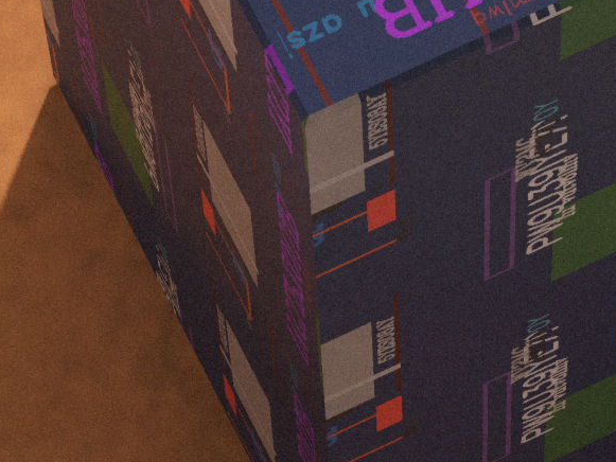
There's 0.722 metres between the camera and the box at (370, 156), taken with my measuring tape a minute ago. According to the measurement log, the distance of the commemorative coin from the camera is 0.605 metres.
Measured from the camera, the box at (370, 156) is 0.722 metres away.
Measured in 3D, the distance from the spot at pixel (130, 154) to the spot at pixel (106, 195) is 0.048 metres.
